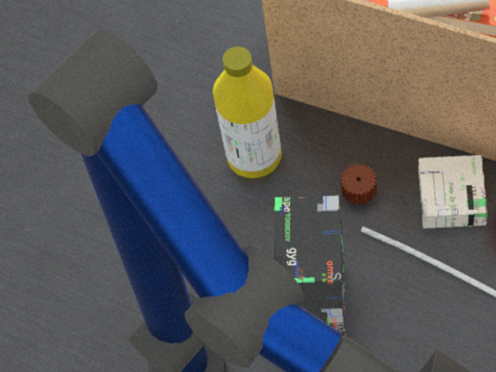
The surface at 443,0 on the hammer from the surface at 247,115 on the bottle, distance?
roughly 25cm

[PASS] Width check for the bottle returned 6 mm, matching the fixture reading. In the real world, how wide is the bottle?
I think there's been a mix-up: it looks like 6cm, not 6 mm.

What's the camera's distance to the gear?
roughly 145cm

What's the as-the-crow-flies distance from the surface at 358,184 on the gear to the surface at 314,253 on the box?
roughly 21cm

